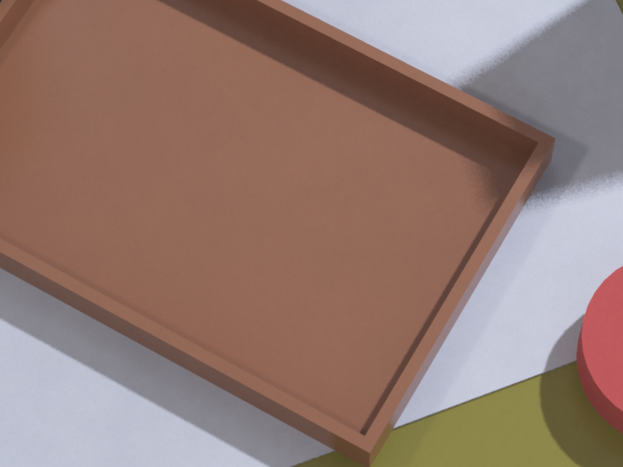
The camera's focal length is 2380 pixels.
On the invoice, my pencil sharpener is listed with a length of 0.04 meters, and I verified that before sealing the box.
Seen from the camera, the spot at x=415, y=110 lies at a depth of 0.83 meters.
